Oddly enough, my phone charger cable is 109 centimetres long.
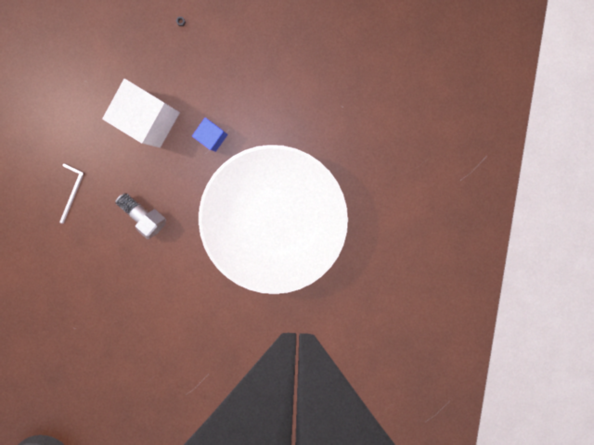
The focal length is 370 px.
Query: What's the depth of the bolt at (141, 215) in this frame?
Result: 45.3 centimetres
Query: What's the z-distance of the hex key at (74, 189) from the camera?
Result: 47.3 centimetres
